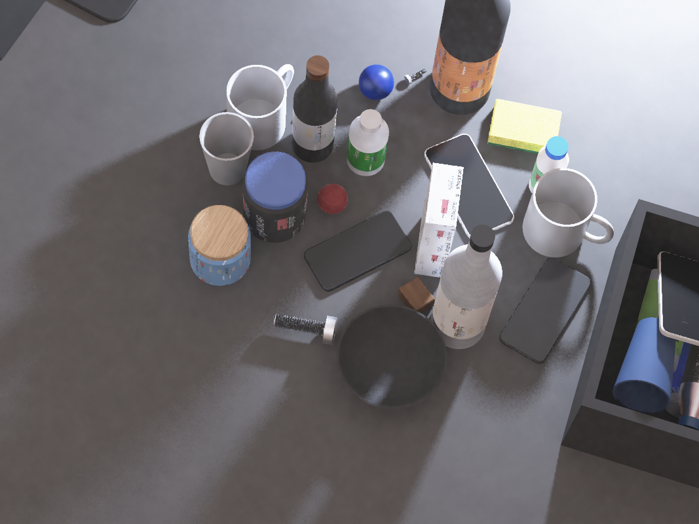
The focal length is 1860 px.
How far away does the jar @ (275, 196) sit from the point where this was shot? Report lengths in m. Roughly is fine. The z-distance from the camera to the jar @ (275, 196) is 2.5 metres.
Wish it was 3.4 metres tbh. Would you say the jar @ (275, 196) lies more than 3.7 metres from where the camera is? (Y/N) N
